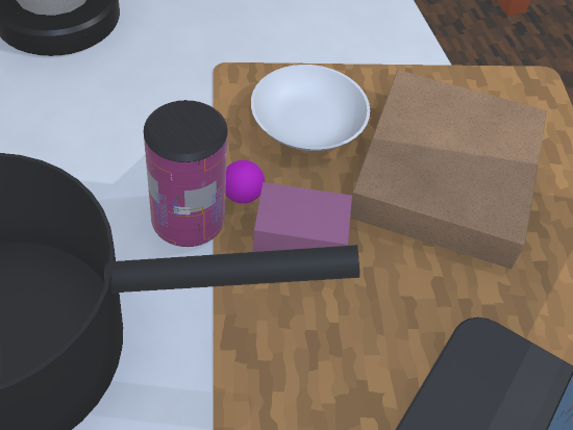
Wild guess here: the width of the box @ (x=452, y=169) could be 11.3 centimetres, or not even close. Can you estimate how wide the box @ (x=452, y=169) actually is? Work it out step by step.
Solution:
Depth ≈ 69.1 cm
Edges: (372, 140), (532, 190)
Apparent size = √((532 − 372)² + (190 − 140)²) = 168 px
Focal length ≈ 760 px
True size = depth × apparent size ÷ focal length = 69.1 × 168 ÷ 760 = 15.3 cm
